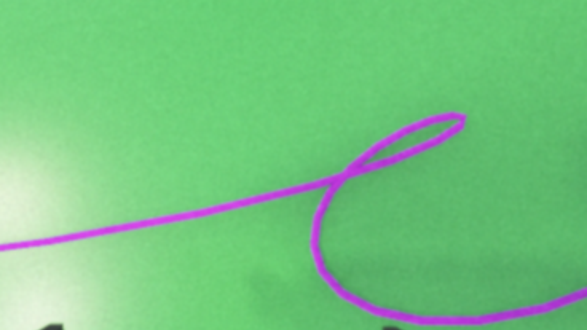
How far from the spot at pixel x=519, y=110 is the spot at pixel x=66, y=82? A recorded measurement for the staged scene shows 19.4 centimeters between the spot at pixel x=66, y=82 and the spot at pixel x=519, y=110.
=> 19.4 centimeters
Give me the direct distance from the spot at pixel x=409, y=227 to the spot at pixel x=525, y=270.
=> around 4.9 centimeters
